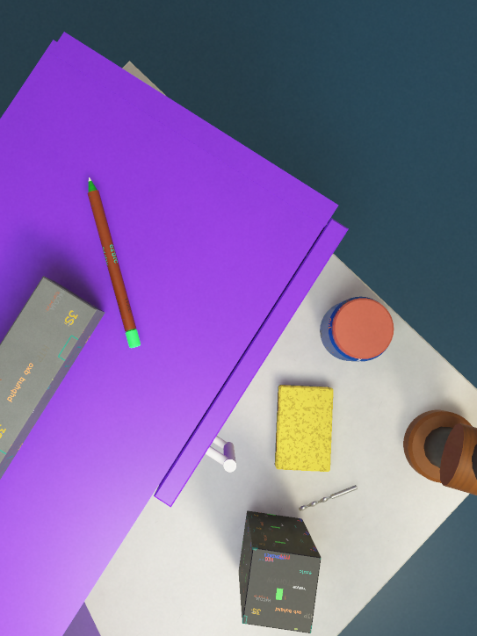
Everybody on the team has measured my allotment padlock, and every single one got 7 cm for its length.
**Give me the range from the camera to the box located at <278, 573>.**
83 cm.

